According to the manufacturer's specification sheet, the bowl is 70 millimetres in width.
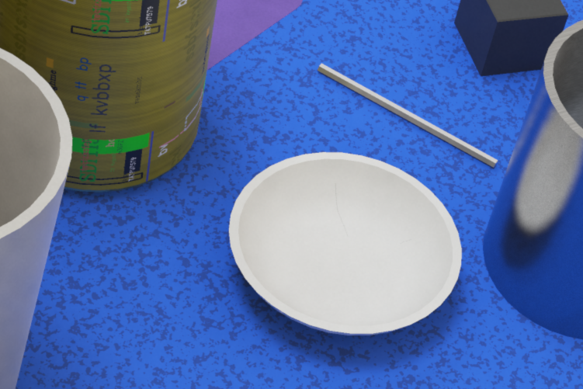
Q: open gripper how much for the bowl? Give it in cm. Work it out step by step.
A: Actual size ~ 7.0 cm (from the question)
Answer: 7.0 cm
